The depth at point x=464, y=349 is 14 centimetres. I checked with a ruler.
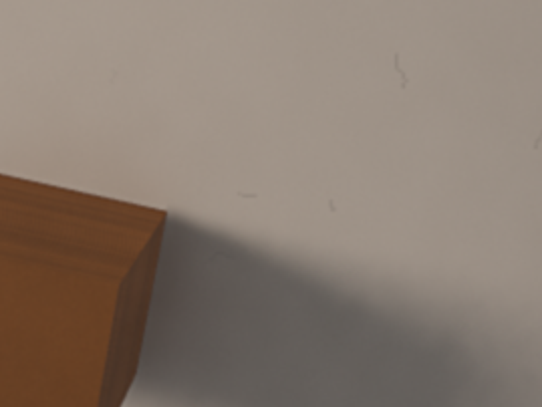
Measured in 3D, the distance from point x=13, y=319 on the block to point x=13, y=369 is 0.8 centimetres.
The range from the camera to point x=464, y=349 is 14 centimetres.
